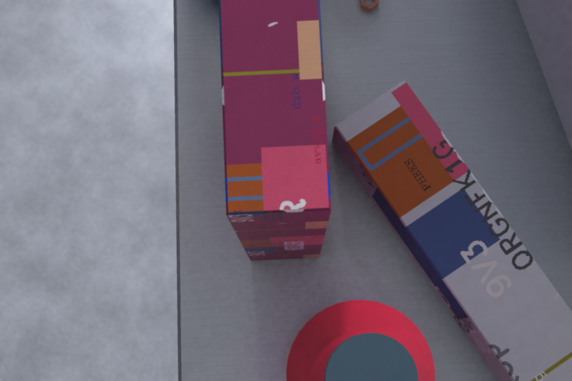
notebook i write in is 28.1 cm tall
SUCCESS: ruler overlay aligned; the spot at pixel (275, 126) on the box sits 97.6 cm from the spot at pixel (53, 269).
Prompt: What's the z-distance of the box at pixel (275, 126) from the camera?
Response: 32.2 cm

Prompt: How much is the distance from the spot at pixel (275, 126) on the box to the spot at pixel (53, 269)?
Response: 97.6 cm

